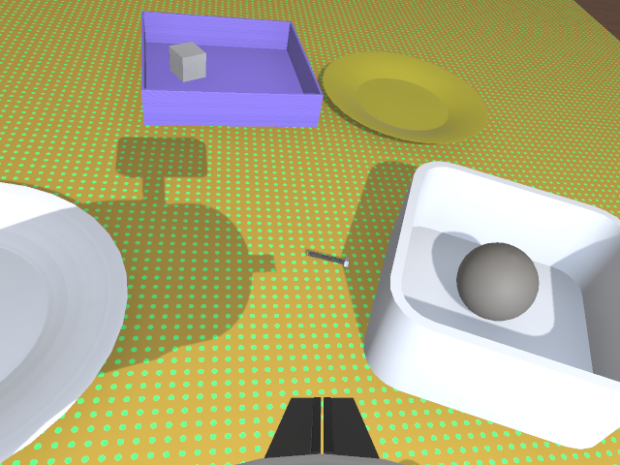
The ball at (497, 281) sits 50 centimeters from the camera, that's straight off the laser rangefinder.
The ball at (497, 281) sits 50 centimeters from the camera.
